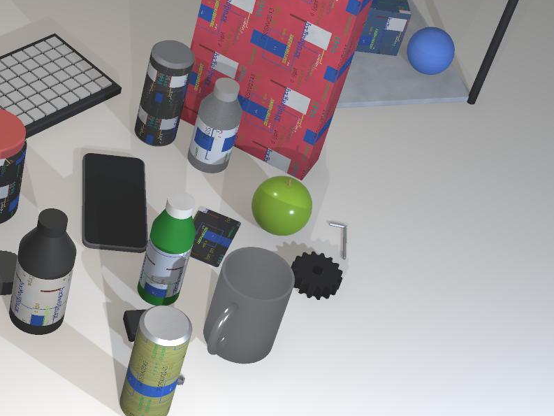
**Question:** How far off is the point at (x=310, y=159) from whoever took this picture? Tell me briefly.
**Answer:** Roughly 1.79 metres from the viewpoint.

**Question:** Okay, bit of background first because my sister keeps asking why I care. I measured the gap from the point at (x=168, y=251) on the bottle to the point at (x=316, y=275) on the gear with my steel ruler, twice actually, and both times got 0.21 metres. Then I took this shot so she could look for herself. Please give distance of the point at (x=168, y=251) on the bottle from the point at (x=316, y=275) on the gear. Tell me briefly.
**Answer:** I get 0.21 metres.

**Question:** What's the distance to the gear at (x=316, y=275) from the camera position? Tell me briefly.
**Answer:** It's 1.66 metres away.

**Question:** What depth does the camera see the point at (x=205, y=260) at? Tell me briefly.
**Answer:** The camera is 1.66 metres from the point at (x=205, y=260).

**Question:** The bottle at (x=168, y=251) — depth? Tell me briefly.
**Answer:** It's 1.54 metres away.

